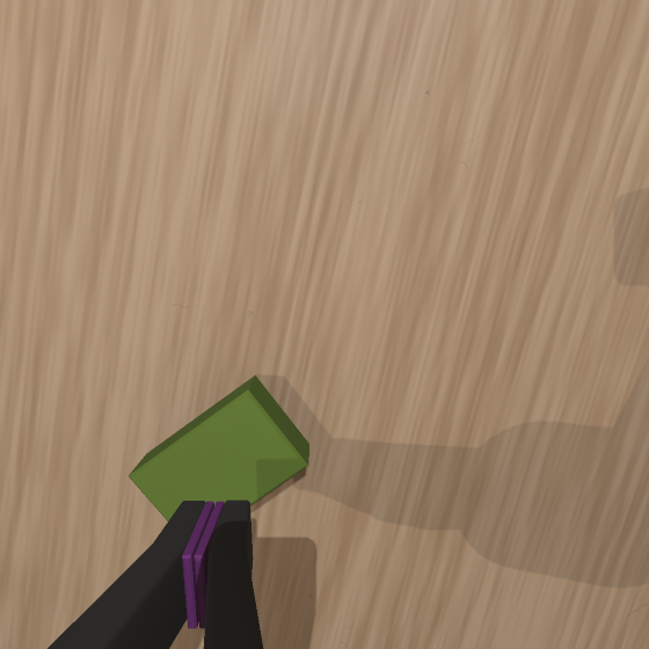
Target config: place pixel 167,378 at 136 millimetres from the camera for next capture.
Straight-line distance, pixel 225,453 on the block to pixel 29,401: 87 millimetres.
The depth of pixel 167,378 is 184 millimetres.
